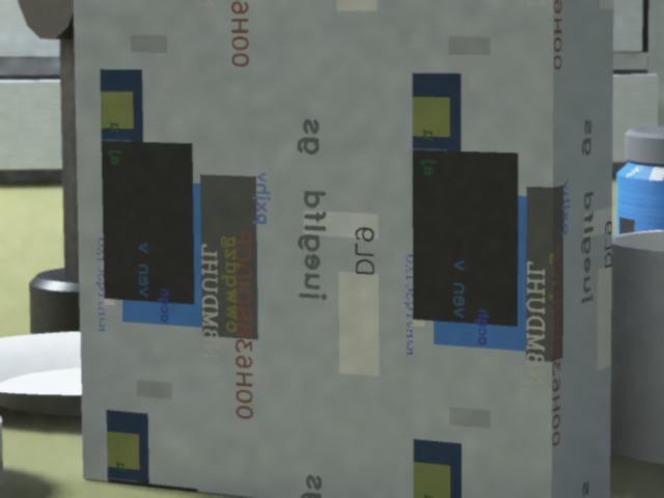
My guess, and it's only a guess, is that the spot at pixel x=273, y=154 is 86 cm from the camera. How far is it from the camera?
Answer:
Roughly 80.8 cm.
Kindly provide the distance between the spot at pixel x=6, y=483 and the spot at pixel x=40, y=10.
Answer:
It's about 39 cm.
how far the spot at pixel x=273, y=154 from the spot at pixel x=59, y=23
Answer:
Estimated: 38.6 cm.
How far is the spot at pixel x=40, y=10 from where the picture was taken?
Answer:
Roughly 117.9 cm.
